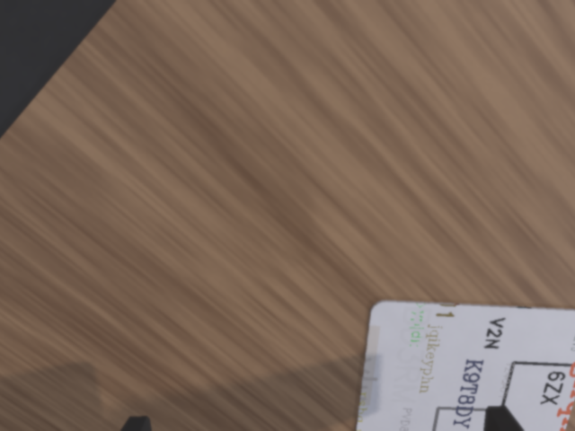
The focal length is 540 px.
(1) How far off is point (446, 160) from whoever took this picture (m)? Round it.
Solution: about 0.11 meters
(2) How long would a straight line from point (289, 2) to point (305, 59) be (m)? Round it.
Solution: about 0.01 meters
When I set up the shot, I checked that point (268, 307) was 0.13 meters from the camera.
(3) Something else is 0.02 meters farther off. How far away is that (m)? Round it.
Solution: 0.15 meters
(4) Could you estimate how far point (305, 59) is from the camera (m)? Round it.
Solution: about 0.11 meters
